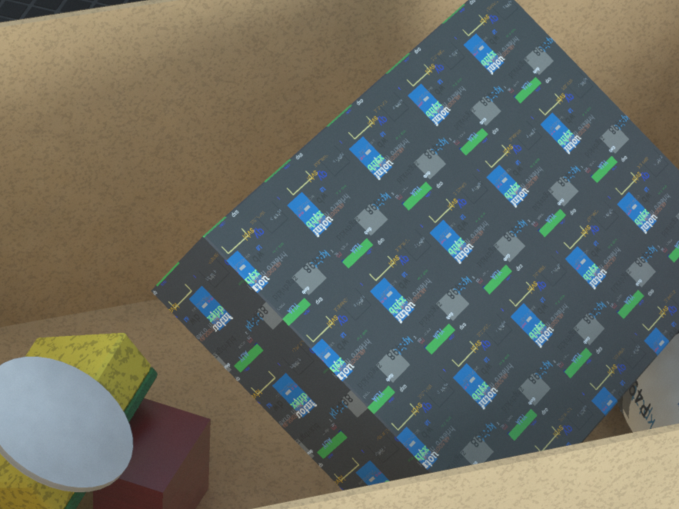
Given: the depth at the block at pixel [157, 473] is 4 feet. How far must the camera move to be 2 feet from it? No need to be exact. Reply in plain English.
That comes to 2 feet.
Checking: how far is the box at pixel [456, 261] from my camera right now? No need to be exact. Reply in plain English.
The distance from the camera to the box at pixel [456, 261] is 4 feet.
